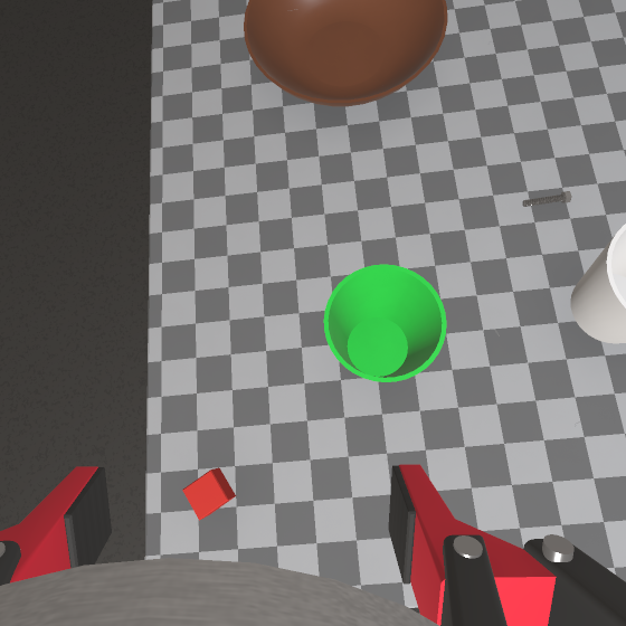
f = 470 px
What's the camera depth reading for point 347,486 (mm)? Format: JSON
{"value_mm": 367}
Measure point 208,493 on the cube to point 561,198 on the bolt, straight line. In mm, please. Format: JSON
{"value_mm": 381}
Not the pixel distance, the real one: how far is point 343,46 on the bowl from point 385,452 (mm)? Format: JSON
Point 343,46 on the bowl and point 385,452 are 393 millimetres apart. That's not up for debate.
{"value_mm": 393}
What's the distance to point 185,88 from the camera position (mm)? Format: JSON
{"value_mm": 479}
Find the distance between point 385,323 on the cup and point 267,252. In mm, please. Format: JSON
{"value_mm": 124}
